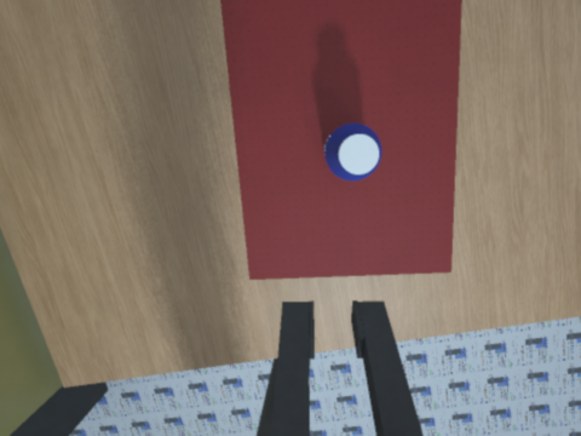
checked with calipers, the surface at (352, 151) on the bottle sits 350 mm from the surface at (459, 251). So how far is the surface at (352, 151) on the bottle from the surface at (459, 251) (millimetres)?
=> 350 mm.
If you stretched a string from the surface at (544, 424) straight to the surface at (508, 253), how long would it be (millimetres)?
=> 2231 mm.
